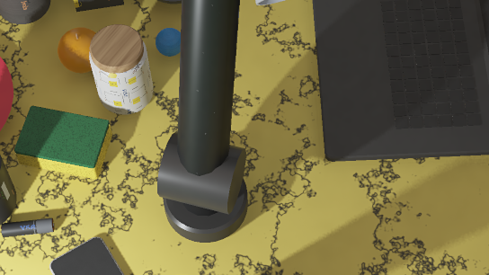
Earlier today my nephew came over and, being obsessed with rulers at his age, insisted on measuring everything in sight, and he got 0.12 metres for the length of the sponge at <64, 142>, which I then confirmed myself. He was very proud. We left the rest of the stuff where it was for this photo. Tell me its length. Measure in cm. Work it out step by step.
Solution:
Physical size = 12.0 cm (as stated)
No estimate is needed, so the answer is 12.0 cm.
